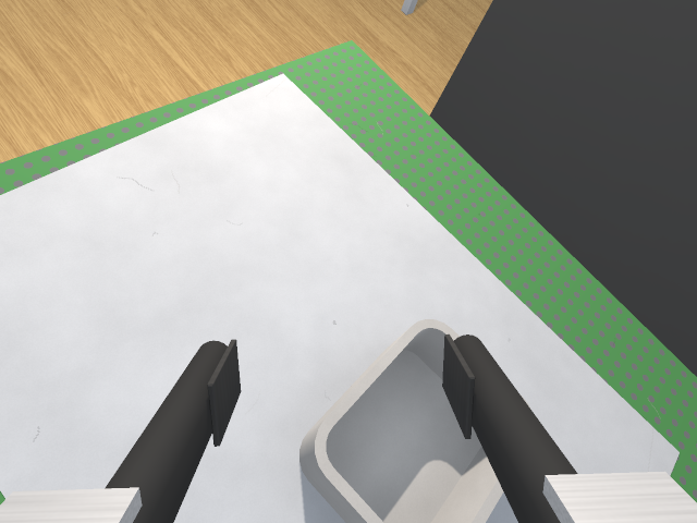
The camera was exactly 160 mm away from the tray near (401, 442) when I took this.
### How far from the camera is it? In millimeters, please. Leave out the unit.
160

